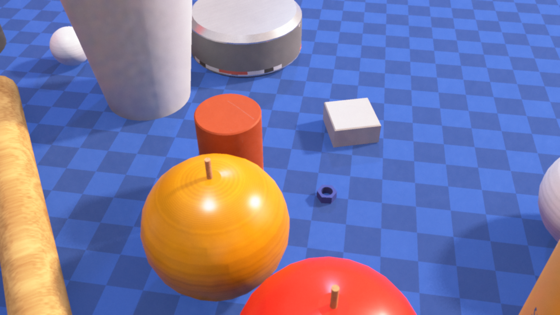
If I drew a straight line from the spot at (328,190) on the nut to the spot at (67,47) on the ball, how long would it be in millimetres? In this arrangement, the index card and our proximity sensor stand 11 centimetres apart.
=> 220 mm
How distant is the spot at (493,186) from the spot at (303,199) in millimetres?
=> 109 mm
